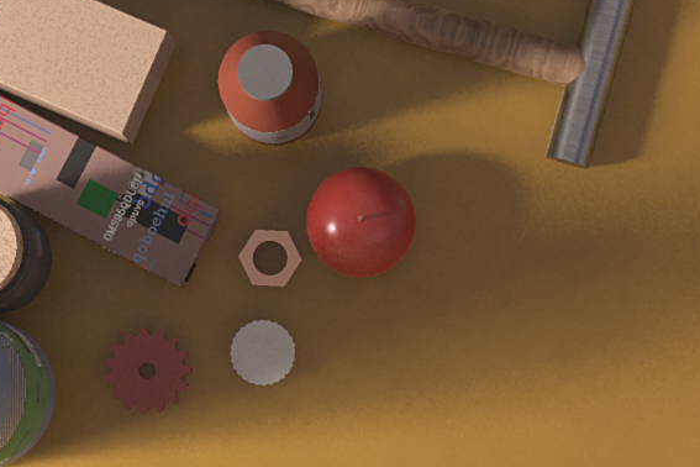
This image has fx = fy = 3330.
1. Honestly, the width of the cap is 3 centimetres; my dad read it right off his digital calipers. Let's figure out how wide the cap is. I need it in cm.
3 centimetres
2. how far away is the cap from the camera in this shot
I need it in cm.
162 centimetres
